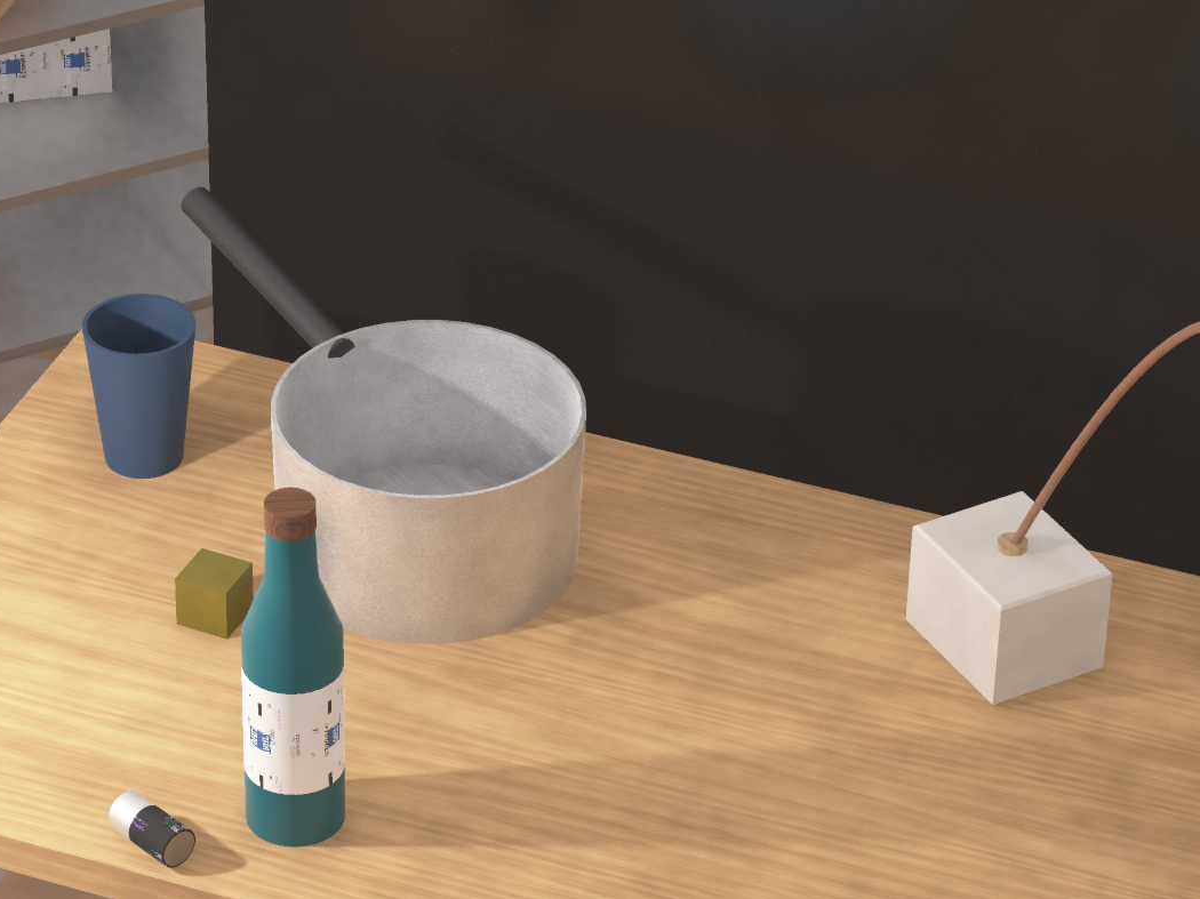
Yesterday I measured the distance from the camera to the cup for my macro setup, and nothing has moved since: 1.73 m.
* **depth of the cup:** 1.73 m.
